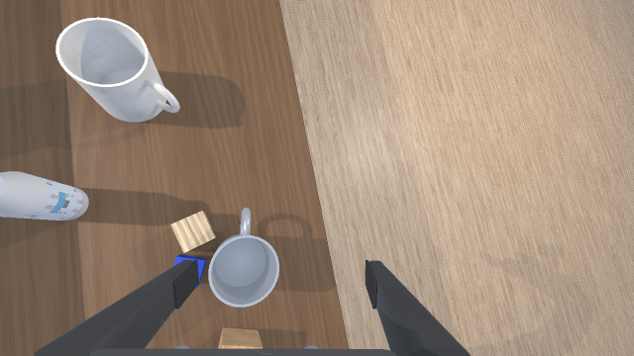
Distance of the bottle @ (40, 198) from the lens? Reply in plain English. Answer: The camera is 26.7 cm from the bottle @ (40, 198).
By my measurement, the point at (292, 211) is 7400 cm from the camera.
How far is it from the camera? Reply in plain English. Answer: 7400 cm can't be right. It looks like about 44.5 cm.
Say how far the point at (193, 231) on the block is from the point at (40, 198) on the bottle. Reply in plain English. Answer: They're about 15.3 cm apart.
